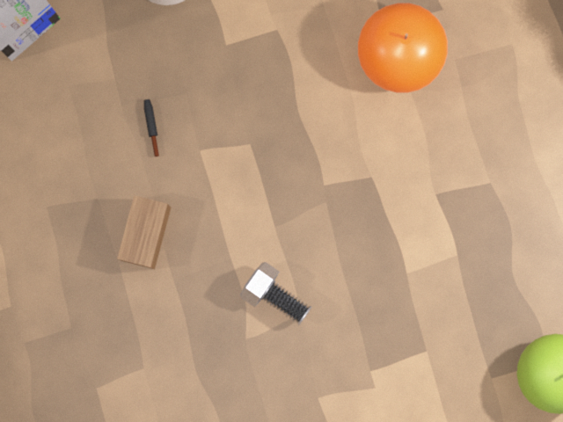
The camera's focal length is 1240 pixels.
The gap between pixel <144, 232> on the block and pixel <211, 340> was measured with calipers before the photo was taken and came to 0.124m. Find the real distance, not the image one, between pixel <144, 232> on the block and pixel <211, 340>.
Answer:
I get 0.124m.
